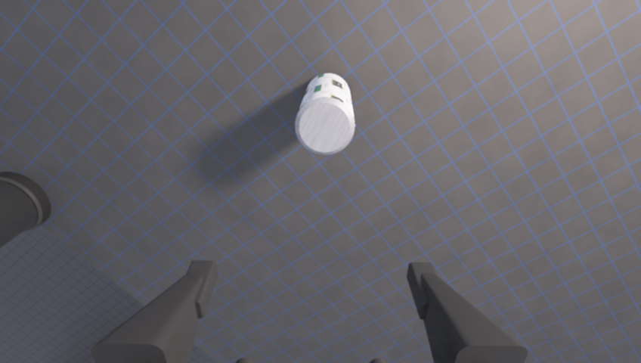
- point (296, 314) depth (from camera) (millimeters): 591
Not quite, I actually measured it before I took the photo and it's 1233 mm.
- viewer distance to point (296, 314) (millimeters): 1233
